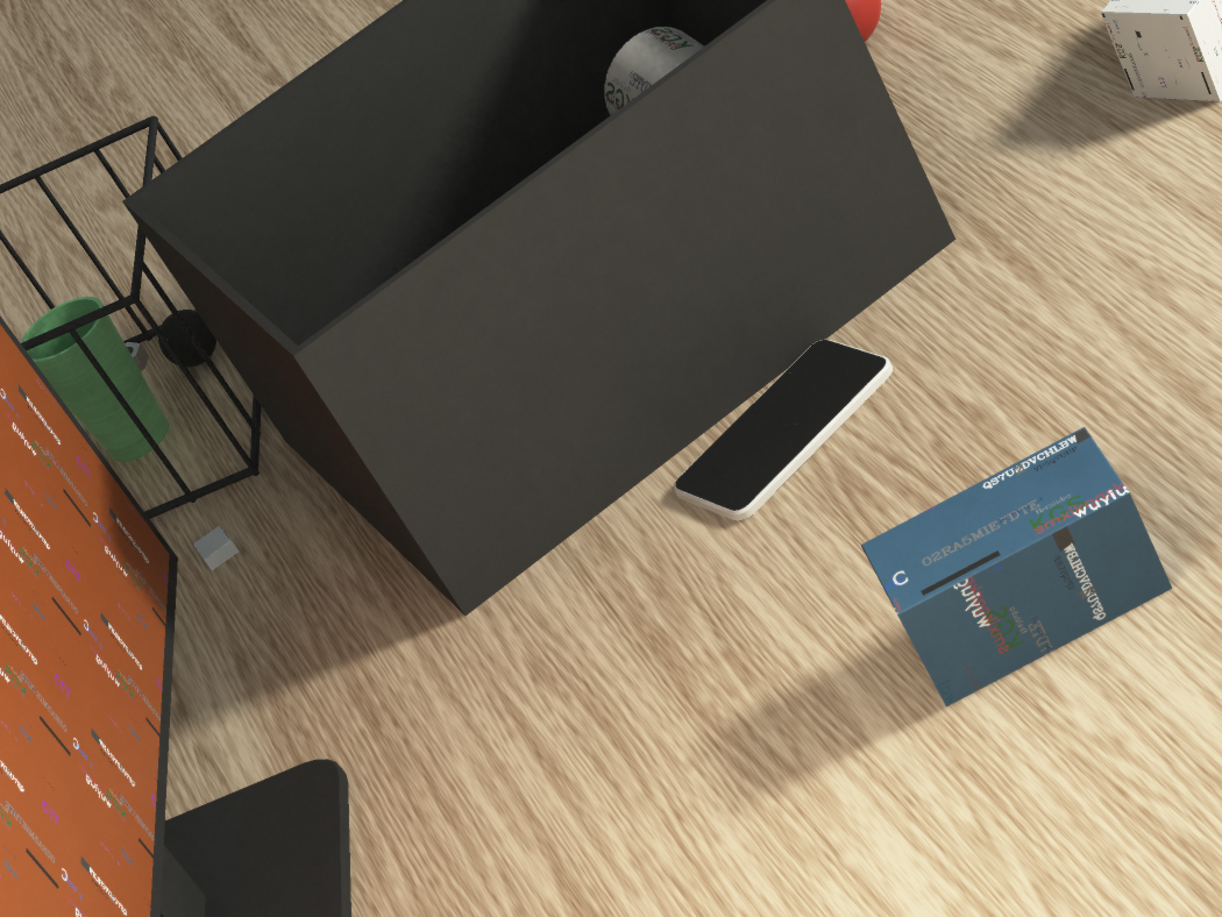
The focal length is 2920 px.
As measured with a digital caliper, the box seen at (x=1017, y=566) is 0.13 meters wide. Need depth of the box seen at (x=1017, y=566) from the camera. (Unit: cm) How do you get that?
Actual size ≈ 13.0 cm (as stated)
Edges: (903, 626), (1133, 504)
Size in pixels = √((1133 − 903)² + (626 − 504)²) = 260 px
Distance = focal length × actual size ÷ size in pixels = 2920 × 13.0 ÷ 260 = 146.0 cm
